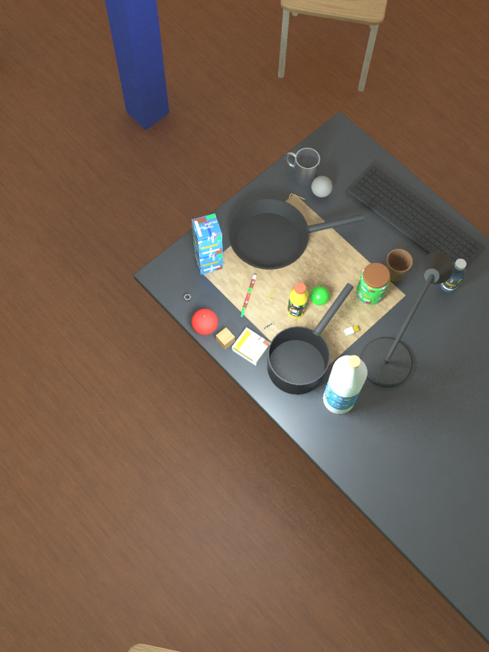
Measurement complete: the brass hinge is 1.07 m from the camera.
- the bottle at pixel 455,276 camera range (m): 2.33
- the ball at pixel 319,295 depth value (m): 2.35
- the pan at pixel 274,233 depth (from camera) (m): 2.49
